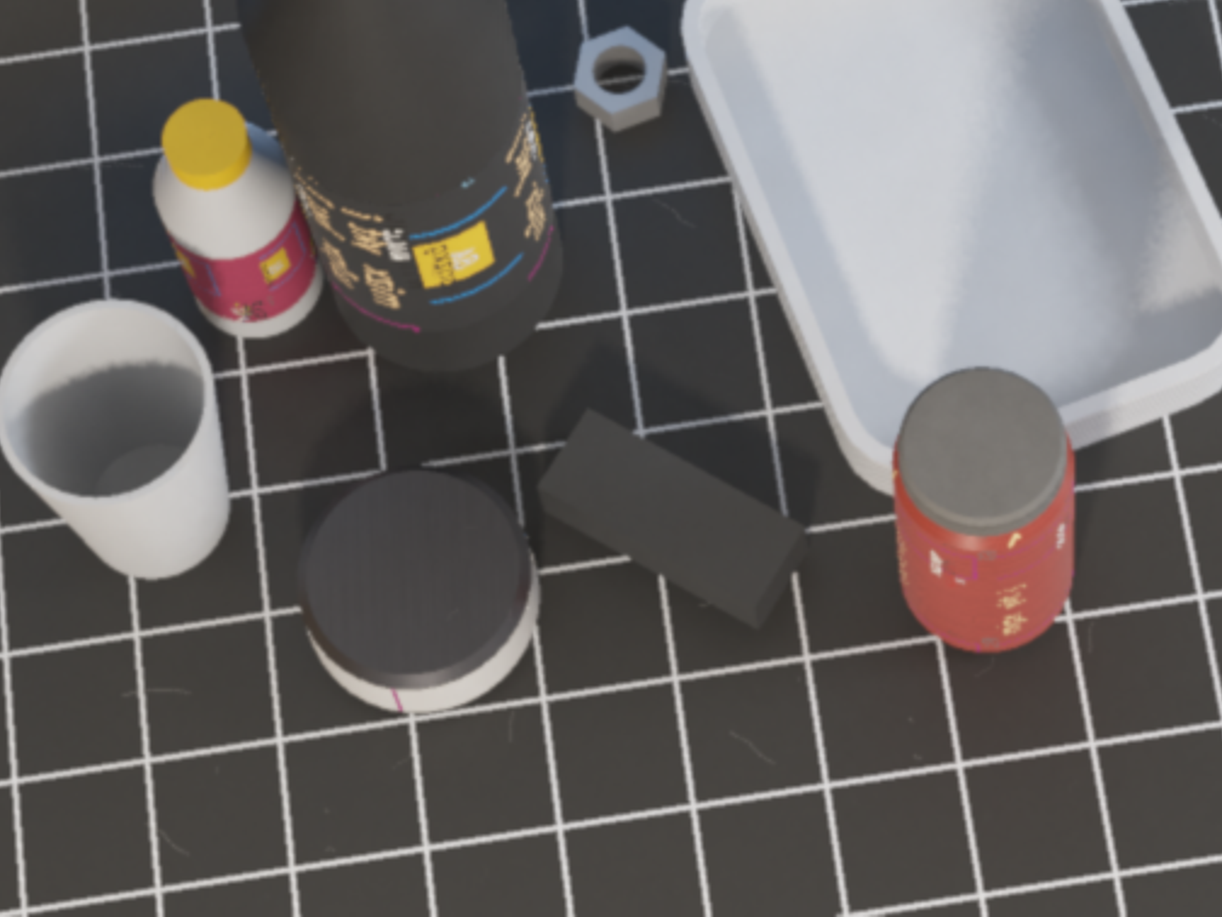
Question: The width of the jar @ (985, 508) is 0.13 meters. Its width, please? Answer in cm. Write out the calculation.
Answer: Physical span ≈ 13.0 cm (as stated)
There's nothing to calculate: the width is 13.0 cm.
